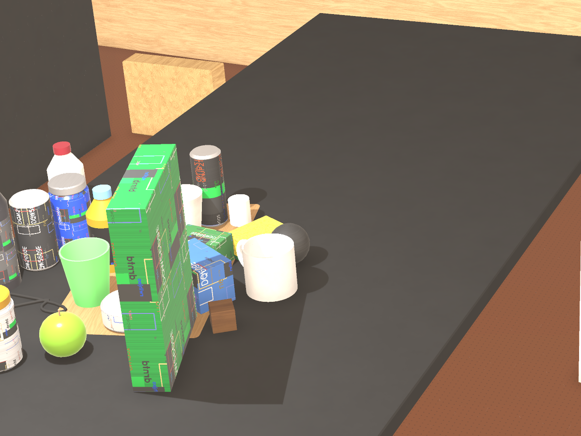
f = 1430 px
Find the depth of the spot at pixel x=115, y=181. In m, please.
2.64 metres
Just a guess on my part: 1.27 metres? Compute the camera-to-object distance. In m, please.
2.64 metres
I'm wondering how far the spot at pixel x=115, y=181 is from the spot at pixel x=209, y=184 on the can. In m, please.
0.3 metres
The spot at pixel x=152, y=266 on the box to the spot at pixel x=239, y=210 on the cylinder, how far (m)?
0.53 metres
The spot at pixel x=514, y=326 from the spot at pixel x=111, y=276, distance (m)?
1.55 metres
